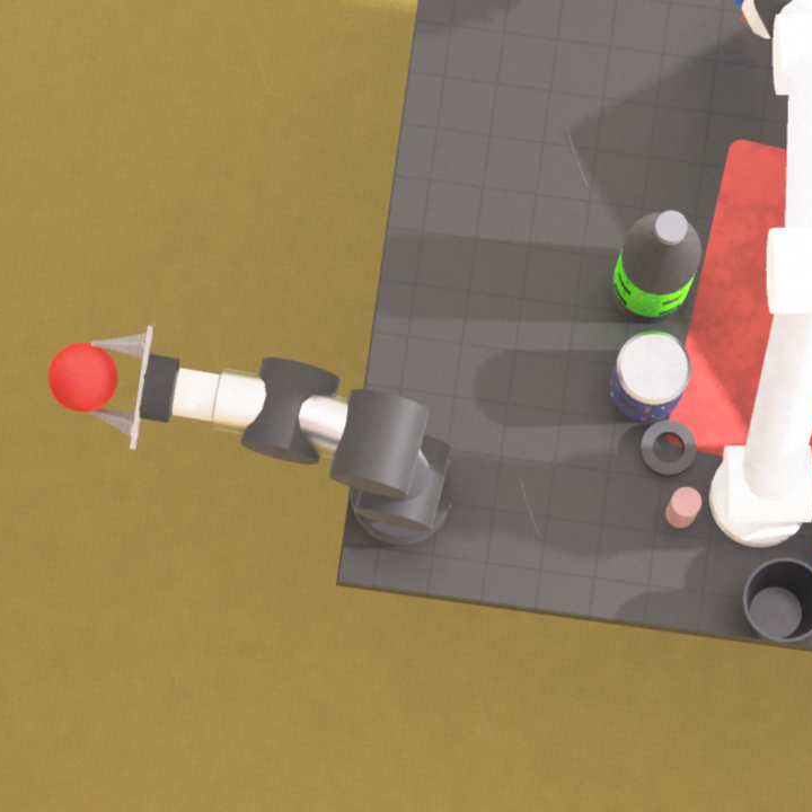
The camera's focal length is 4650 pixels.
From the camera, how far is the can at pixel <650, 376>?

4.61 metres.

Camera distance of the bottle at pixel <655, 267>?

4.52 metres.

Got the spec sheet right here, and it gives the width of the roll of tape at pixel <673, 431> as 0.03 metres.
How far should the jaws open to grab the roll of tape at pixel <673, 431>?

0.03 metres.

